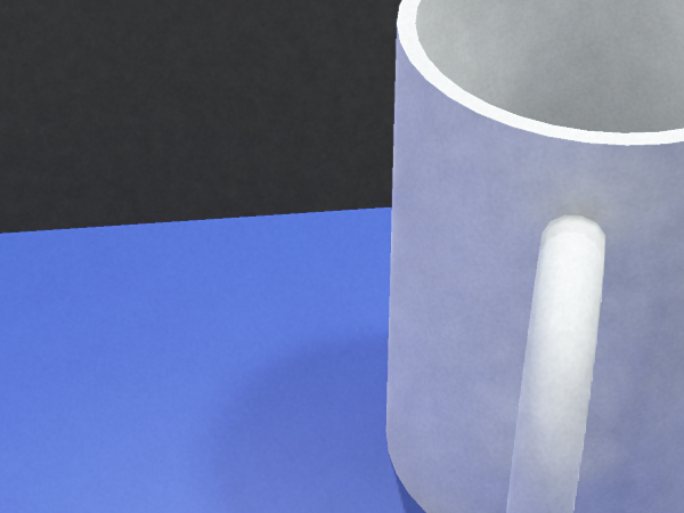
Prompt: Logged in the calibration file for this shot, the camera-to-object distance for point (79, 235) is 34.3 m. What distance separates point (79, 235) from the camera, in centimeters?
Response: It looks closer to 34.3 centimeters, so I'd double-check that 34.3 m.

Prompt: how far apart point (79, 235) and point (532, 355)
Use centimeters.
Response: about 17.1 centimeters

